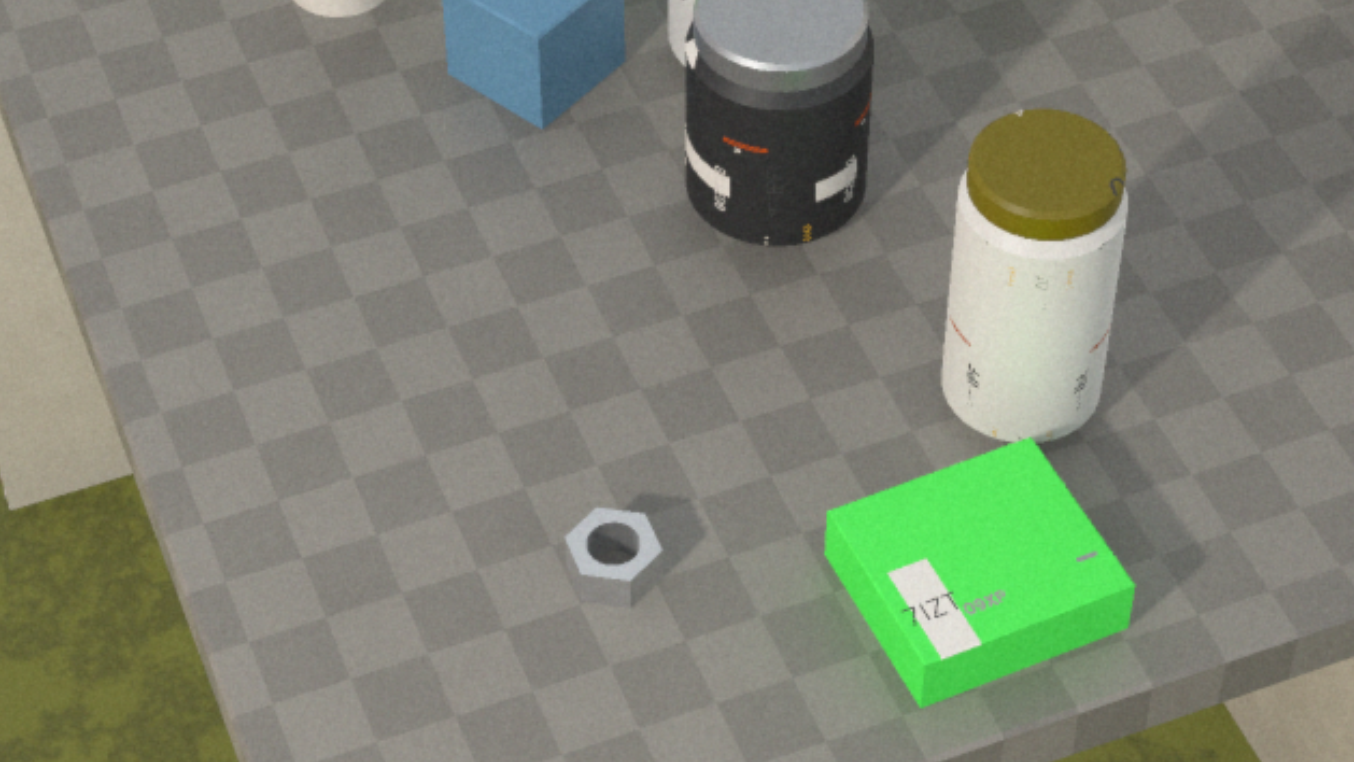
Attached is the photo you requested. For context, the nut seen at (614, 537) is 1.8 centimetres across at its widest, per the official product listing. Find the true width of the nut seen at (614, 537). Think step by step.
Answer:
Actual size = 1.8 cm (given)
Answer: 1.8 cm
